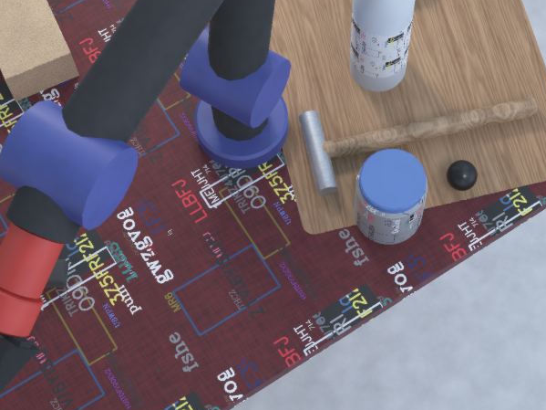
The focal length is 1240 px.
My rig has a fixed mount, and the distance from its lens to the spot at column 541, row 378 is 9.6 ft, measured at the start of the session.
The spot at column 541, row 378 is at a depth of 9.6 ft.
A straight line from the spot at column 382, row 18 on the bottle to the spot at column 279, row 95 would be 0.7 ft long.
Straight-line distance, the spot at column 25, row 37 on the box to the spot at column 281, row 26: 1.4 ft.
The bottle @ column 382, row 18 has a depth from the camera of 6.1 ft.
